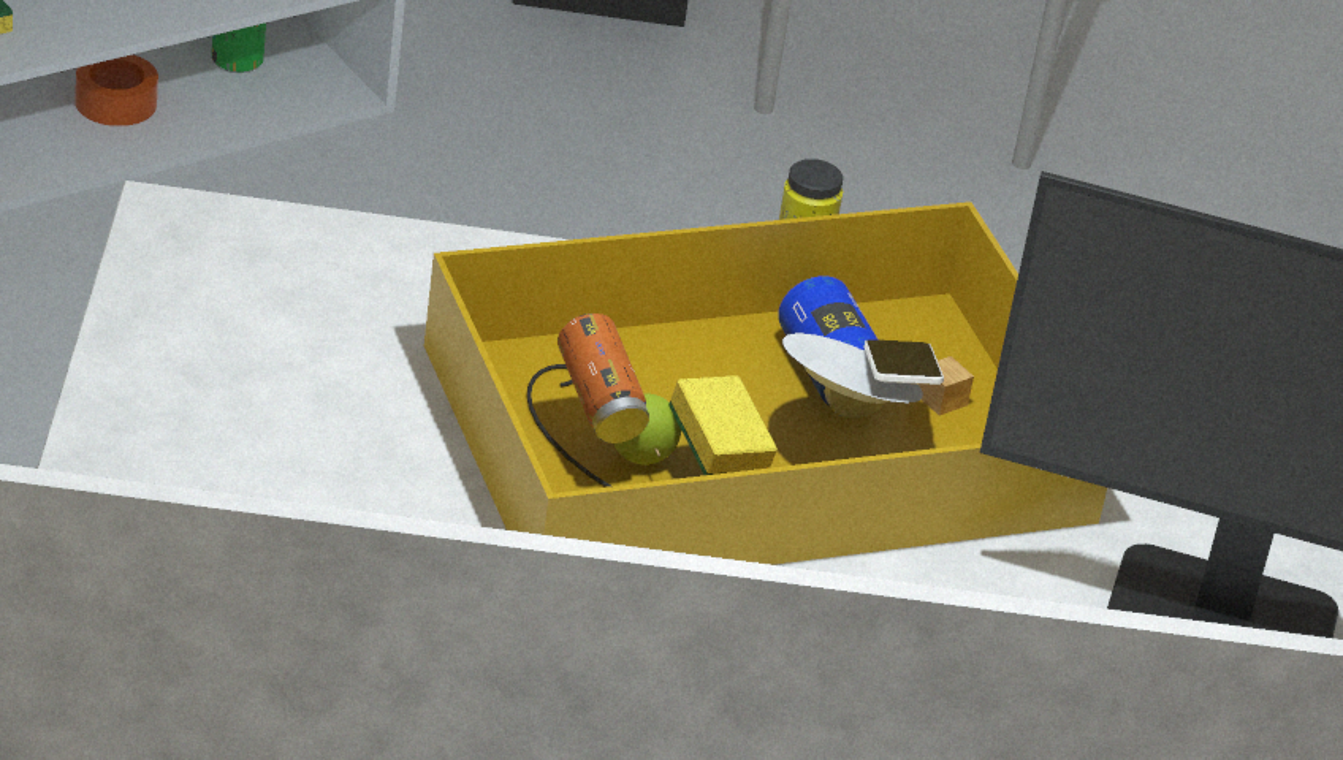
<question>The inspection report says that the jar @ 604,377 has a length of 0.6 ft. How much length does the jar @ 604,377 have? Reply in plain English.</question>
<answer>From what you told me, 0.6 ft.</answer>
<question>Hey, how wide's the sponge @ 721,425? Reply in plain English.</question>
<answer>0.3 ft wide.</answer>
